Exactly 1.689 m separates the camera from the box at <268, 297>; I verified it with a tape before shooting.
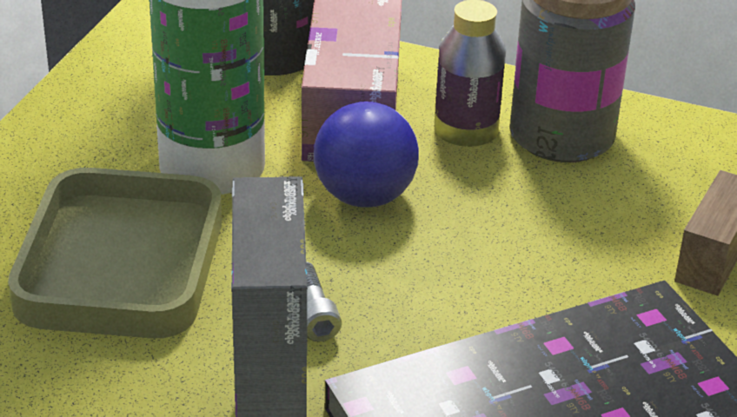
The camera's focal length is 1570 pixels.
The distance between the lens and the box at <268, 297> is 1.689 m.
